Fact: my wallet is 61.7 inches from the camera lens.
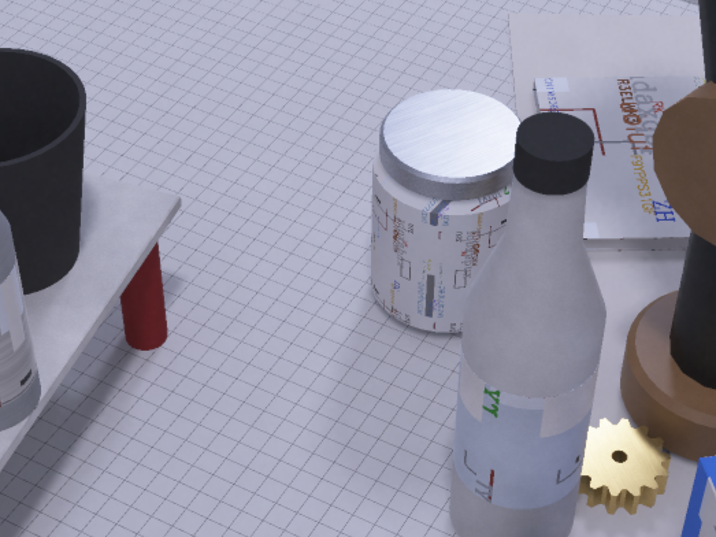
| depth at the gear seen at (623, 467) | 30.8 inches. |
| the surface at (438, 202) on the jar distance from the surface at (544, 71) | 10.2 inches. |
